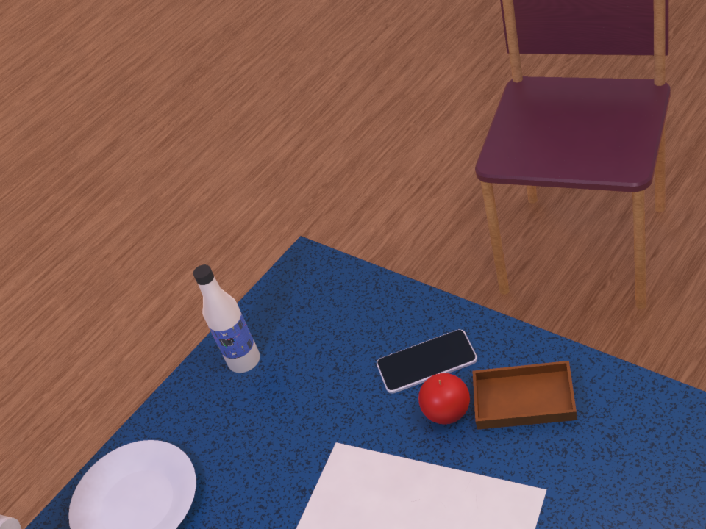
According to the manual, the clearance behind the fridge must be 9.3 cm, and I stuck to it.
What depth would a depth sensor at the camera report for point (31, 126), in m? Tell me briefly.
Depth: 4.01m.

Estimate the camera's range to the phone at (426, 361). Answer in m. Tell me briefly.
The camera is 1.66m from the phone at (426, 361).

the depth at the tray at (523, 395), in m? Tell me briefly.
Estimated at 1.58m.

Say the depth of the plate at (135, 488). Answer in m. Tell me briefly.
Maybe 1.62m.

